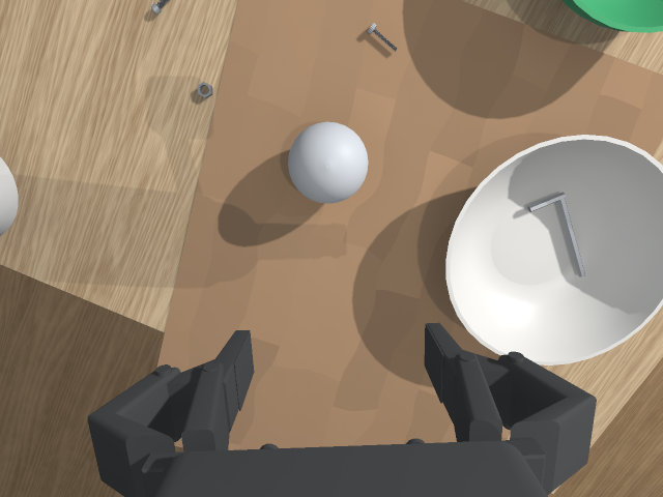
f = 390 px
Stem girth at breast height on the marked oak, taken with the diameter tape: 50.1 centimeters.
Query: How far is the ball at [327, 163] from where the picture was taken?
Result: 25.1 centimeters
